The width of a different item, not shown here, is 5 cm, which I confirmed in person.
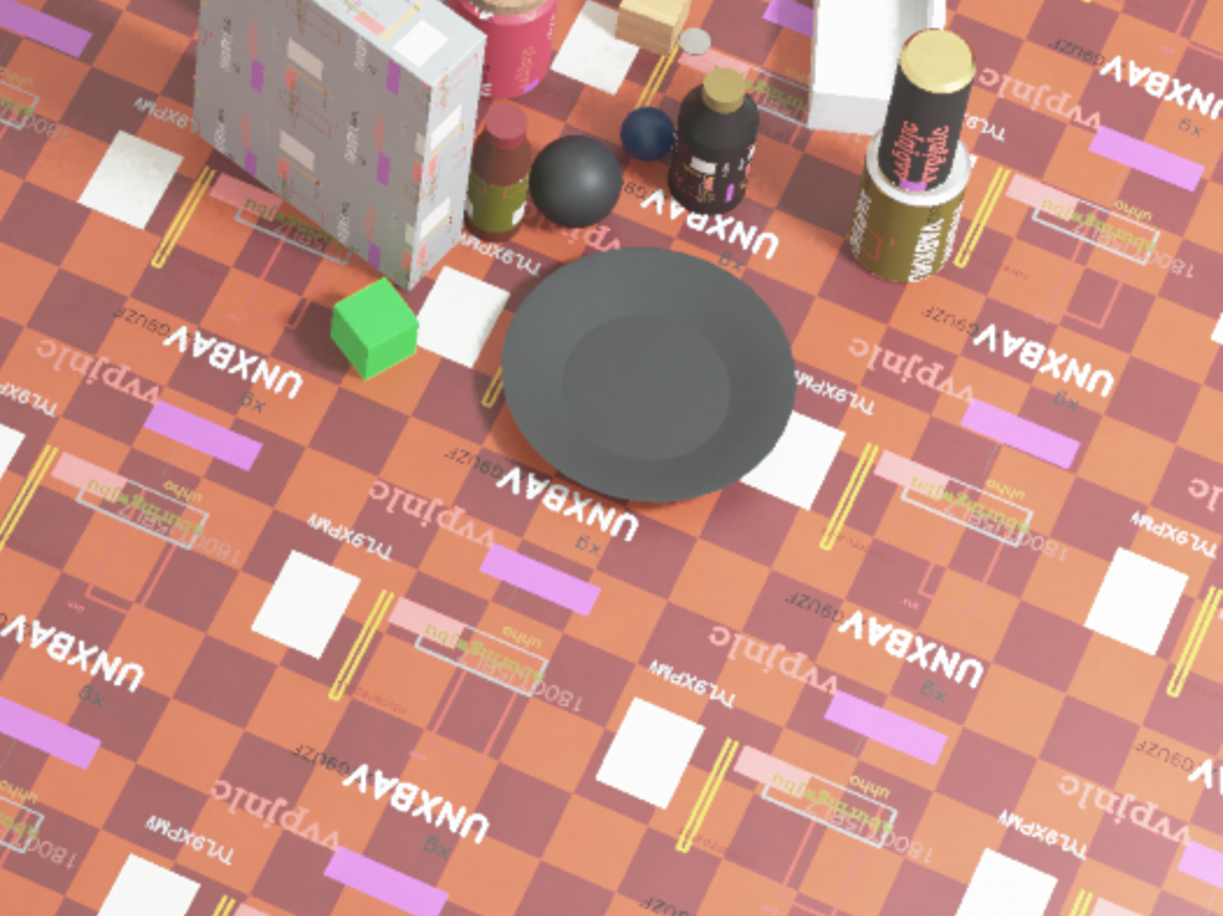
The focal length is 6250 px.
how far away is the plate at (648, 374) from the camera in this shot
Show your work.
True size ≈ 20.6 cm
Opposite edges: (502, 374), (795, 374)
Size in the image = 795 - 502 = 293 px
Distance = focal length · true size / size in the image = 6250 · 20.6 / 293 = 439.4 cm
